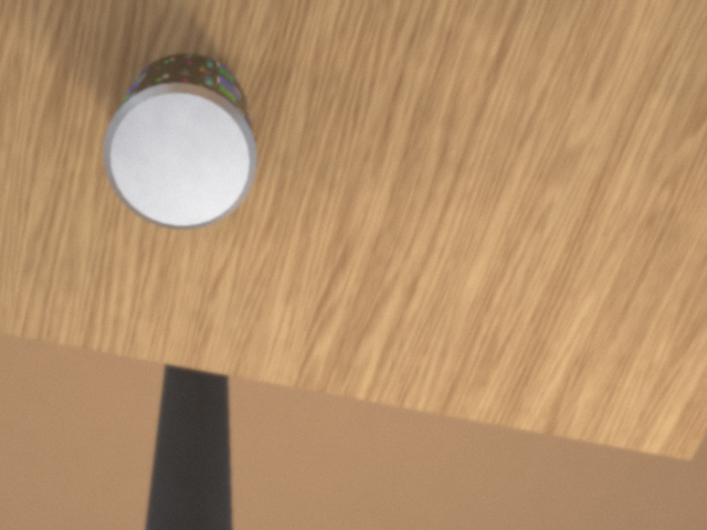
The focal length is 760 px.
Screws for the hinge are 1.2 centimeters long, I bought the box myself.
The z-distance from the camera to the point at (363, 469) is 177.4 centimeters.
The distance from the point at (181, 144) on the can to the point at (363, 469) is 151.4 centimeters.
